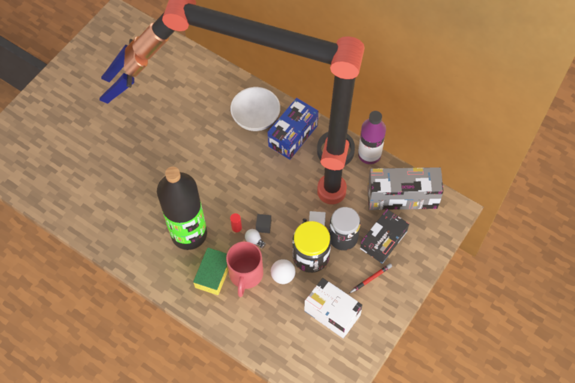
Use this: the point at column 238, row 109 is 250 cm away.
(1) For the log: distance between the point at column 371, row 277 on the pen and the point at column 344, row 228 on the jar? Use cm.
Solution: 16 cm
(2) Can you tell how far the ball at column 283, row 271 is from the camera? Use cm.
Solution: 223 cm
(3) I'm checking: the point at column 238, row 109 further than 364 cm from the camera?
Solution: no
